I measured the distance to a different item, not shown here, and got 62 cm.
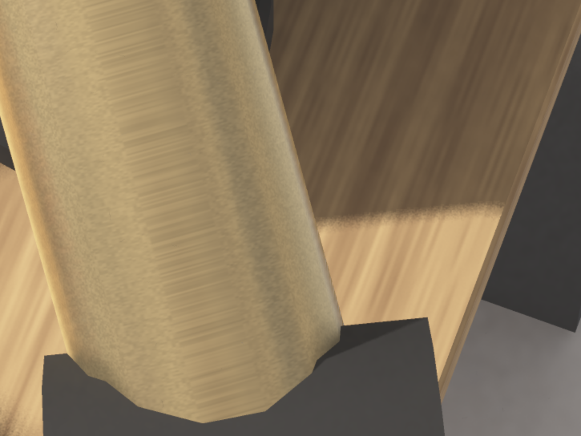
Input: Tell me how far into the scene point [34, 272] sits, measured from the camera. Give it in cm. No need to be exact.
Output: 126 cm
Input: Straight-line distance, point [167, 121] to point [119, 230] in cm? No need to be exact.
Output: 3 cm
